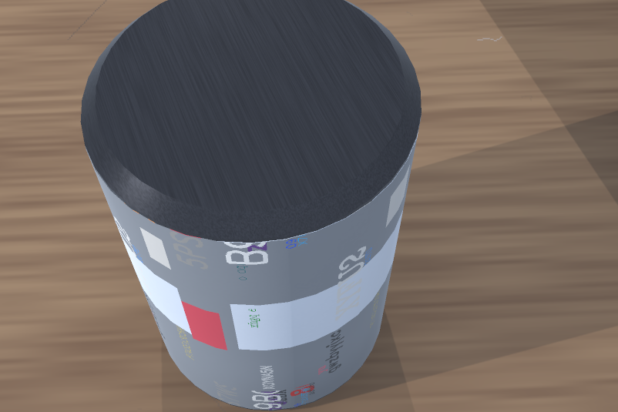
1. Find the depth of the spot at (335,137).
15.2 centimetres.
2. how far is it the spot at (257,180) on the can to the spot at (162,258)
3 centimetres.
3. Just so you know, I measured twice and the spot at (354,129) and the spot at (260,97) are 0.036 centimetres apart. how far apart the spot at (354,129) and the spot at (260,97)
It looks closer to 2.1 centimetres, so I'd double-check that 0.036 centimetres.
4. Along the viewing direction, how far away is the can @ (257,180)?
14.6 centimetres.
